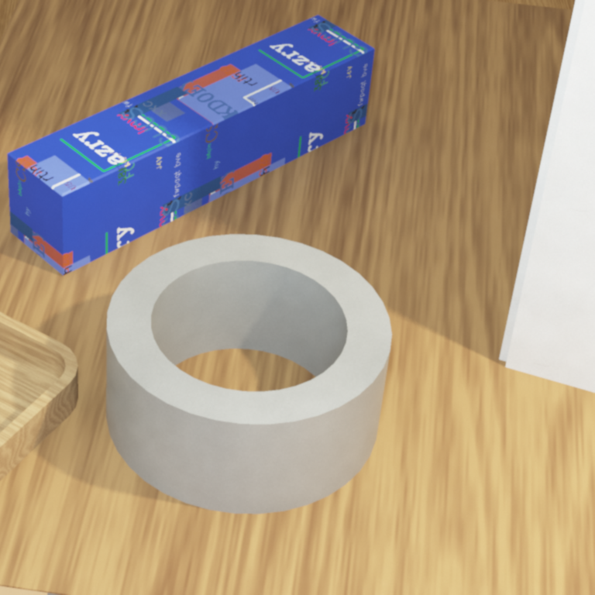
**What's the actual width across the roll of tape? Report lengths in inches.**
4.2

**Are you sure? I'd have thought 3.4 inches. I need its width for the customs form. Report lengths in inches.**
4.2

